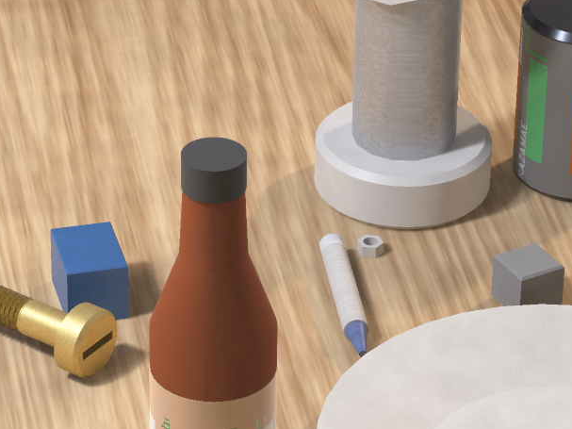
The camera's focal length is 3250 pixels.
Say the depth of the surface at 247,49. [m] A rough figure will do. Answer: about 2 m
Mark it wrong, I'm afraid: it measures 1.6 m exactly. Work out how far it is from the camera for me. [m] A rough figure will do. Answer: 1.6 m
